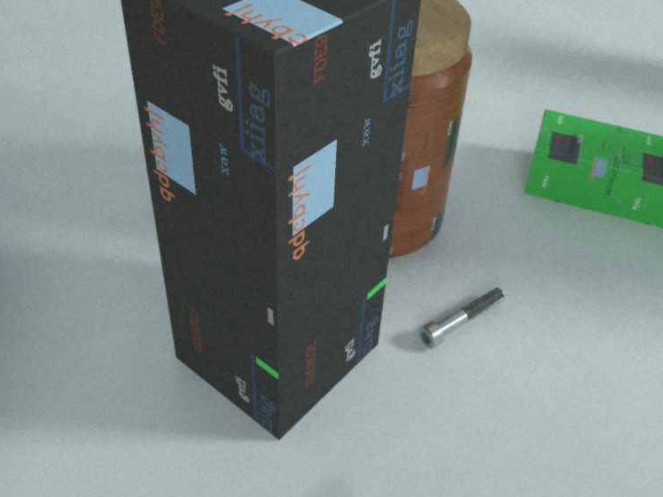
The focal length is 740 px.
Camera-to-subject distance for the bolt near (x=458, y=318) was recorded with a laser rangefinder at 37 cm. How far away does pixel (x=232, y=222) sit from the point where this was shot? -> 25.9 cm
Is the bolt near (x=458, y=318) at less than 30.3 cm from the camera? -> no
